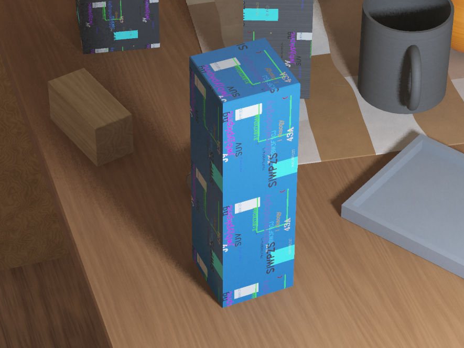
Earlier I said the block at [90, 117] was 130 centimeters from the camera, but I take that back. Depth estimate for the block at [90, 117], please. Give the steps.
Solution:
Physical size ≈ 9.9 cm
Opposite edges: (54, 78), (127, 154)
Size in pixels = sqrt((127 - 54)^2 + (154 - 78)^2) = 105 px
Focal length ≈ 1680 px
Distance = focal length * physical size / size in pixels = 1680 * 9.9 / 105 = 158.4 cm
